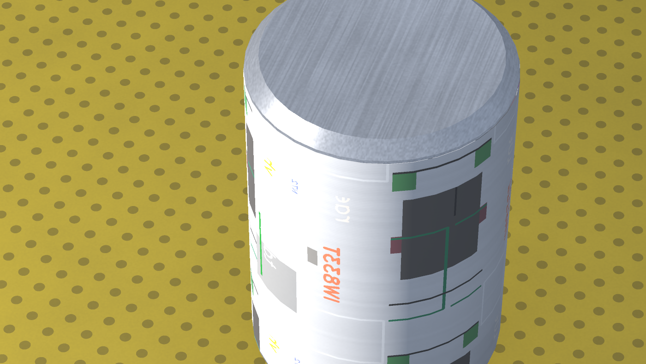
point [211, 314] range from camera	69 cm
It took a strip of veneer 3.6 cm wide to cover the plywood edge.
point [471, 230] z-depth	61 cm
